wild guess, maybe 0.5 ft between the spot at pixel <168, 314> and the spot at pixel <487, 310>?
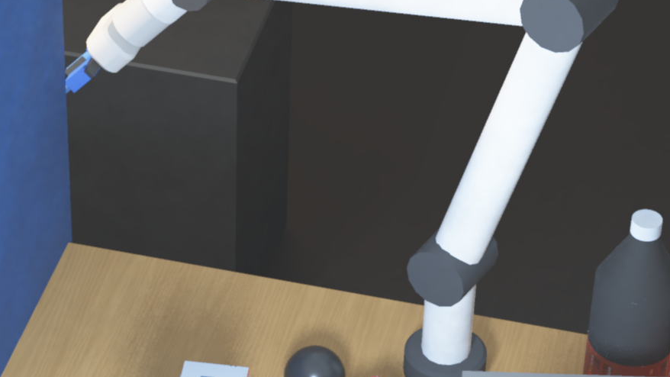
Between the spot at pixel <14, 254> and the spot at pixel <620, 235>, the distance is 6 ft.
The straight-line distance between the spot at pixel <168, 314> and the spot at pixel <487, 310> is 4.7 ft.
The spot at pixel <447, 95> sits 15.4 ft from the camera.
